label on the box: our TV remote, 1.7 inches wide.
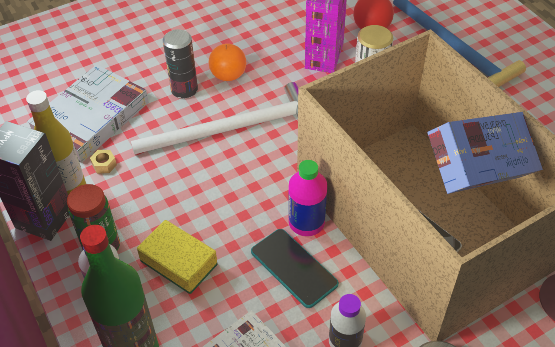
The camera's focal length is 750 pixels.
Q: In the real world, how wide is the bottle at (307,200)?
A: about 2.3 inches
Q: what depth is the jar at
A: about 43.9 inches
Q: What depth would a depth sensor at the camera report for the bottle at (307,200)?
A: about 45.8 inches
